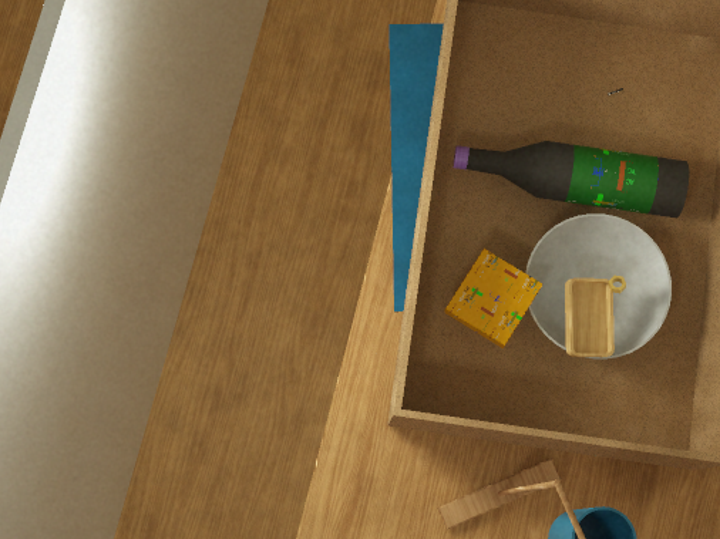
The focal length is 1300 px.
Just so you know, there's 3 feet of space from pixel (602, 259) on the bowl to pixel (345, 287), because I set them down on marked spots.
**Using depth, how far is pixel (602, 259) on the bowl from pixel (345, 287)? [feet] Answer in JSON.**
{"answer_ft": 3}

